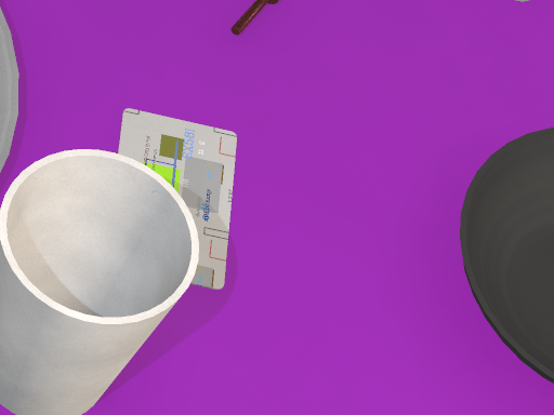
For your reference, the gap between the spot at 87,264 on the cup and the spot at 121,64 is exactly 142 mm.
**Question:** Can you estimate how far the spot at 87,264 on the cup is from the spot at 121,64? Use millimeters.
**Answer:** 142 mm

